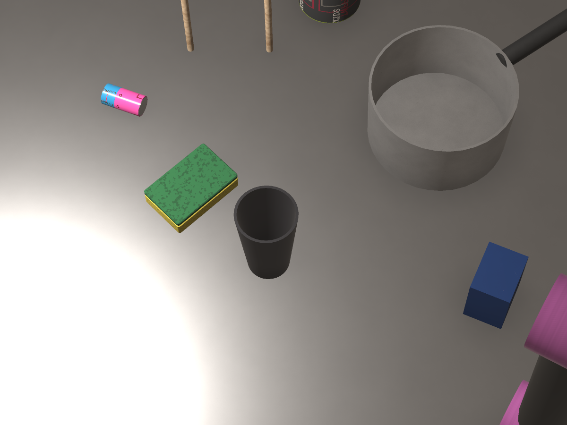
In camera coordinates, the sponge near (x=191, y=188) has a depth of 1.5 m.
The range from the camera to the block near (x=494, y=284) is 1.4 m.
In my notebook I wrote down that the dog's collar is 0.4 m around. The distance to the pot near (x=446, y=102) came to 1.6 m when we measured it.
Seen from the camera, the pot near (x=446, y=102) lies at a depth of 1.6 m.
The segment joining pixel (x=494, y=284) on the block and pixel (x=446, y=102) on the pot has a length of 0.3 m.
